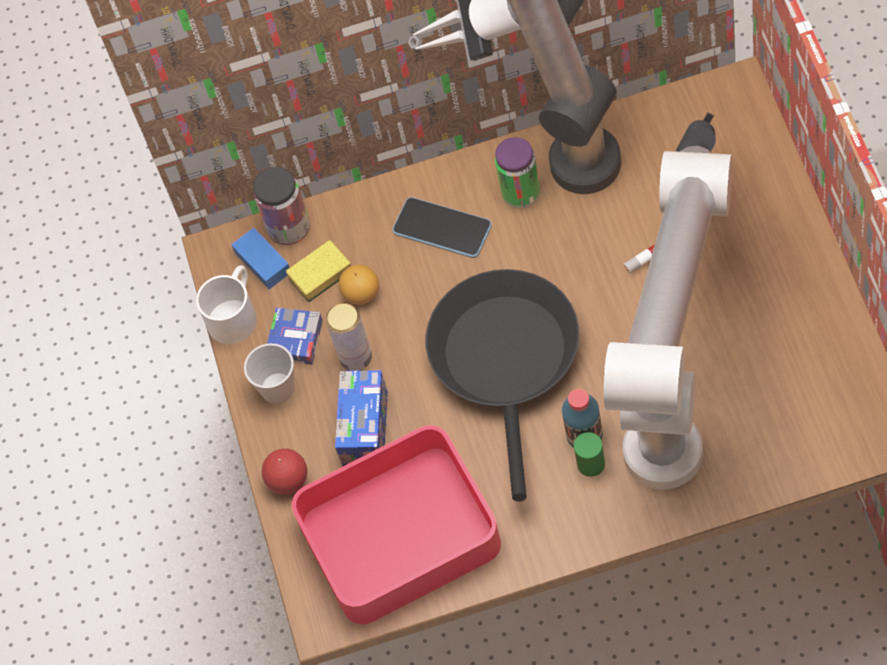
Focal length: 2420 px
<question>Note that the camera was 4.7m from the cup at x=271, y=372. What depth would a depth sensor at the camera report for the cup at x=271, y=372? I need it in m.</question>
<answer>4.7 m</answer>
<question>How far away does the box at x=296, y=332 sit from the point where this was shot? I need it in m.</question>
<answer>Approximately 4.71 m</answer>
